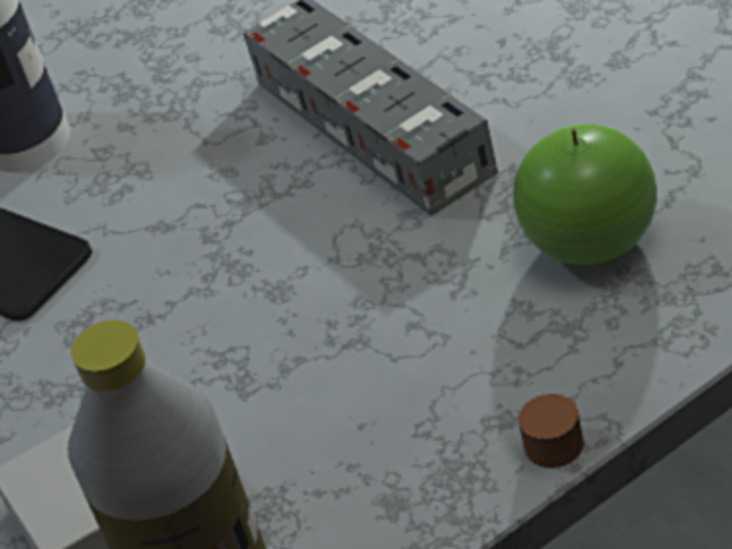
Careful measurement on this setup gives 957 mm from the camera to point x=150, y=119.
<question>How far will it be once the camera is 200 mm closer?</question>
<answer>757 mm</answer>
